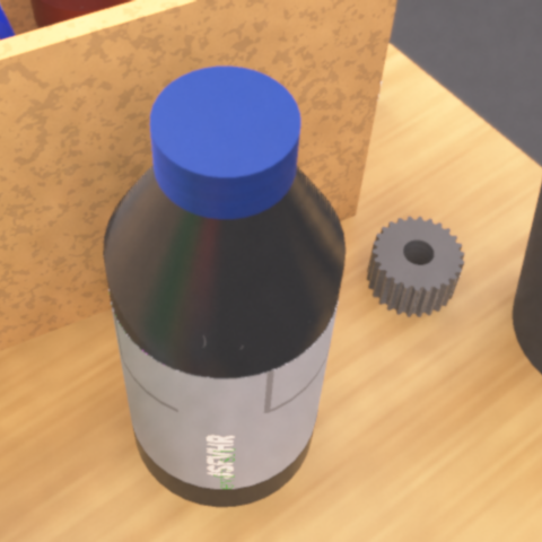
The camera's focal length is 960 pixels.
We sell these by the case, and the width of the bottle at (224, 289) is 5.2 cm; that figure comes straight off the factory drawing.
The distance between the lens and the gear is 30 cm.
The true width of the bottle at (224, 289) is 5.2 cm.
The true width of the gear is 2.8 cm.
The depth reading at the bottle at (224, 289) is 19.3 cm.
